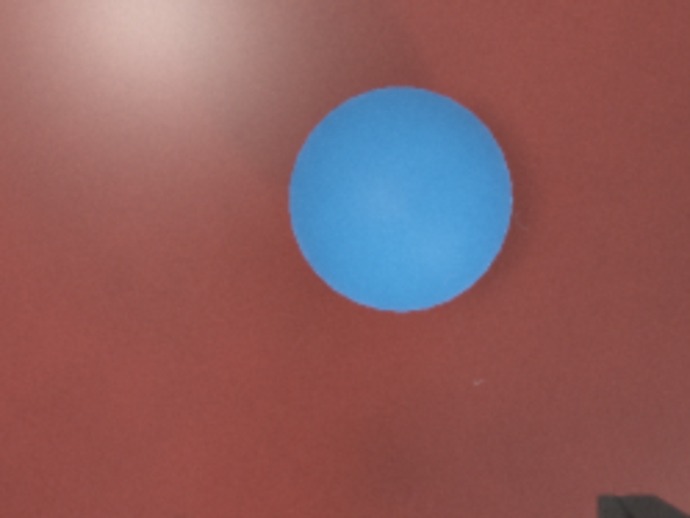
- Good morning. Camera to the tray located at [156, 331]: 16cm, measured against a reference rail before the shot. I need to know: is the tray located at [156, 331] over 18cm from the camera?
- nope
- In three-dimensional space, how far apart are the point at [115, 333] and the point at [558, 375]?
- 7.7cm
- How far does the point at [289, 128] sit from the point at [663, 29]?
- 6.2cm
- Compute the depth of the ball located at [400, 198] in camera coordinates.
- 12.2cm
